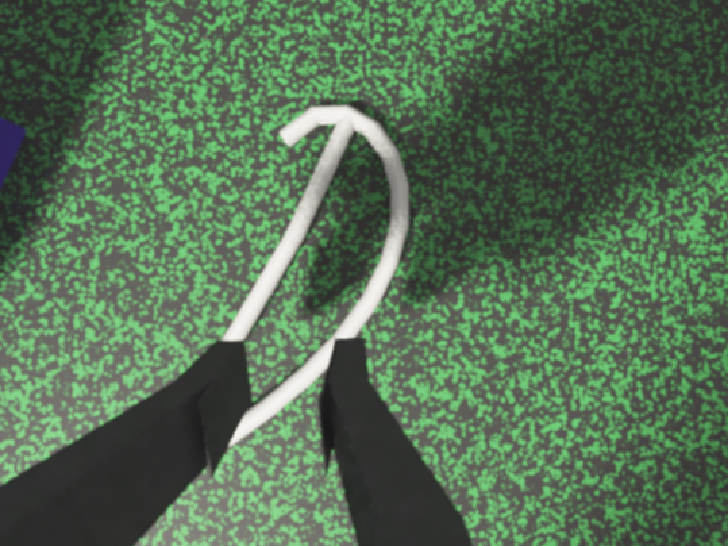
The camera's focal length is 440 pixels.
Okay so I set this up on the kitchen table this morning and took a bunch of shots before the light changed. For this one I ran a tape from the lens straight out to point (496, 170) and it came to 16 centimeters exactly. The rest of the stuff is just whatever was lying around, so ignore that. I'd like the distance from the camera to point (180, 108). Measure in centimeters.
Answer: 15.9 centimeters
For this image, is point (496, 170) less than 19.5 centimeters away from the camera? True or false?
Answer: true
